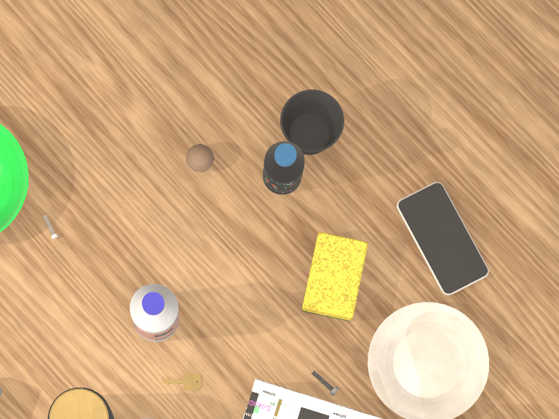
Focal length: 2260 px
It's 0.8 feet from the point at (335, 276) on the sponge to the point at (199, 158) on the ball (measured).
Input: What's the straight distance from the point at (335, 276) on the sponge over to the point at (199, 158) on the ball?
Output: 0.8 feet
